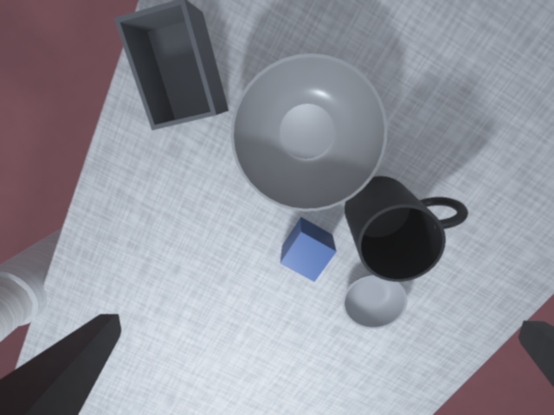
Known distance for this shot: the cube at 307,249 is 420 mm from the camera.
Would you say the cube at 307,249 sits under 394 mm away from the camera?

No

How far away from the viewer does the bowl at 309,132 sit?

Around 418 mm

